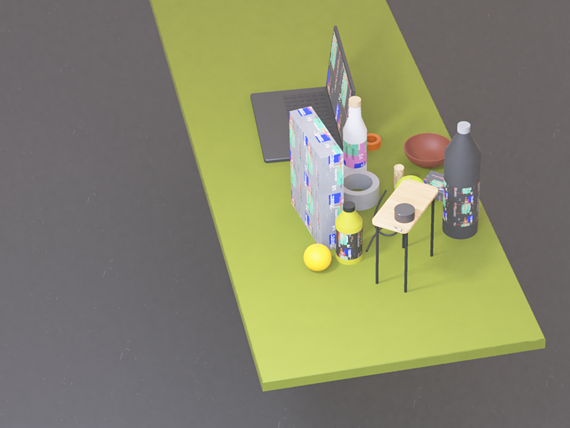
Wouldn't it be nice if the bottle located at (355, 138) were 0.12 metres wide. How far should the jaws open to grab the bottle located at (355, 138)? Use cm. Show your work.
Depth ~ 509.7 cm
Opposite edges: (343, 134), (366, 134)
Span in pixels = 366 - 343 = 23 px
Focal length ~ 2020 px
Real span = depth * span in pixels / focal length = 509.7 * 23 / 2020 = 5.8 cm
